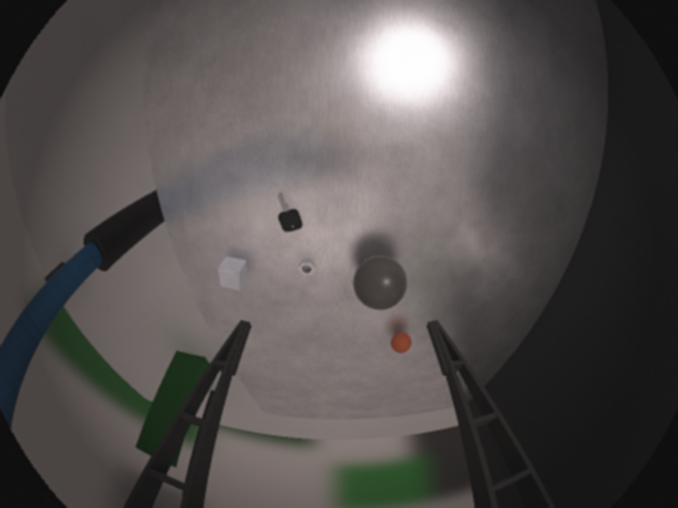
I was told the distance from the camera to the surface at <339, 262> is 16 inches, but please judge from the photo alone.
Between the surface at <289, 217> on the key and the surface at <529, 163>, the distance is 13 inches.
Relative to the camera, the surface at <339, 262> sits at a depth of 12 inches.
